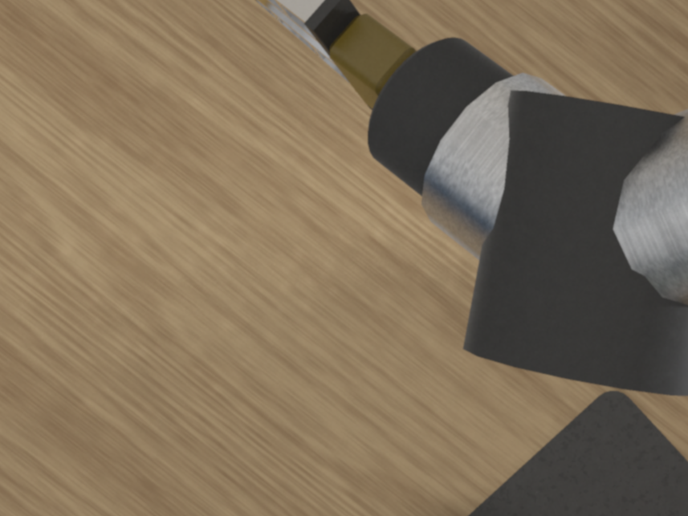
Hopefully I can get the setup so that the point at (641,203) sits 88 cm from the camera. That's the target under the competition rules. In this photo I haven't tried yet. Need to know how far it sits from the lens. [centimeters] Estimated at 76.6 cm.
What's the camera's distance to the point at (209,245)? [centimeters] It's roughly 130.7 cm from the lens.
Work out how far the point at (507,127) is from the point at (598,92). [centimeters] approx 49.3 cm
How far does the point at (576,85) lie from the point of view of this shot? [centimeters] 129.5 cm.
